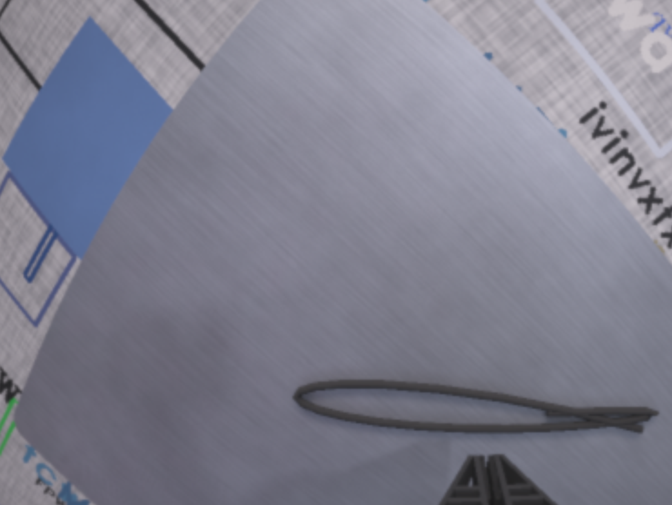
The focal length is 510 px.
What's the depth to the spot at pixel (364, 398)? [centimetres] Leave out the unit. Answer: 18
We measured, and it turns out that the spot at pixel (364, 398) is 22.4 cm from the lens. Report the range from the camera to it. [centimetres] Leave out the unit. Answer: 22.4
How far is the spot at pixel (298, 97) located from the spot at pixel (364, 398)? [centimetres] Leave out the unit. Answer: 13.3
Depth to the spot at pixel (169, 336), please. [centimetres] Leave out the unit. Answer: 23.7
